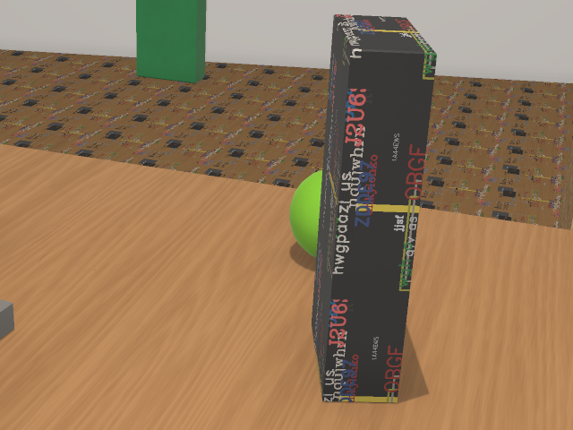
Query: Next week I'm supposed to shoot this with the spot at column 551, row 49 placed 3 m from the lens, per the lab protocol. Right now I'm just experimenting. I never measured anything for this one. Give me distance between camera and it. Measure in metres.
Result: 3.69
